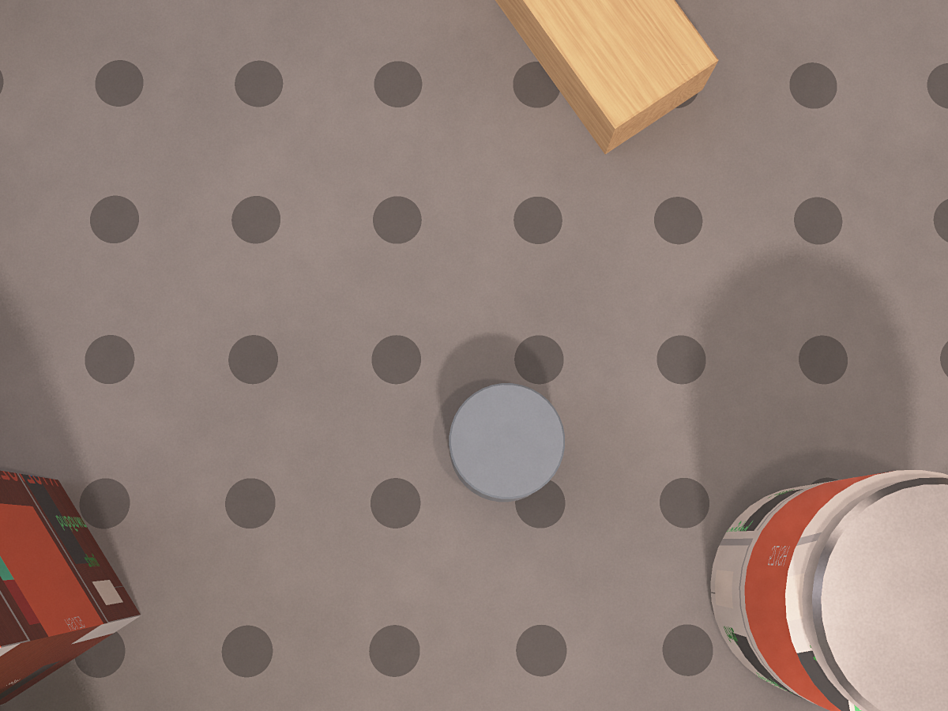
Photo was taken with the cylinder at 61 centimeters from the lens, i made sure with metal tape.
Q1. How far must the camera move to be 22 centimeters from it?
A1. 39 centimeters

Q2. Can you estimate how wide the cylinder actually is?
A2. 5.1 centimeters

